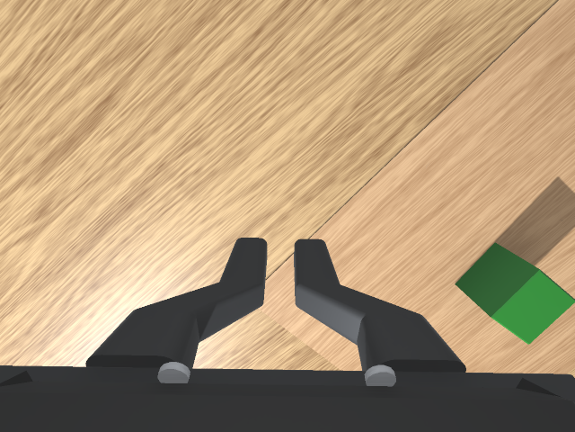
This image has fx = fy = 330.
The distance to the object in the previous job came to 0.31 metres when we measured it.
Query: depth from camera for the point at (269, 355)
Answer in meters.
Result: 0.27
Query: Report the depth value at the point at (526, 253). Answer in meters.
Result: 0.26
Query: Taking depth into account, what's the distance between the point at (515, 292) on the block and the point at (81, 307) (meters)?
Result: 0.3
